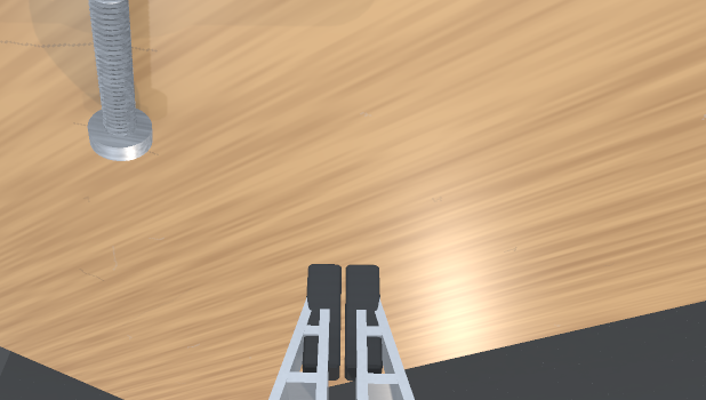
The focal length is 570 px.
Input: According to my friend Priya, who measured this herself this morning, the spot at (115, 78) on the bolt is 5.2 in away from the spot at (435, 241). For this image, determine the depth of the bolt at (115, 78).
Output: 5.8 in
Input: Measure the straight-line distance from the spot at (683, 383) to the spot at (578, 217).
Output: 102.2 in
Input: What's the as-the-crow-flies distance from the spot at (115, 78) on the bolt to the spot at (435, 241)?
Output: 5.2 in
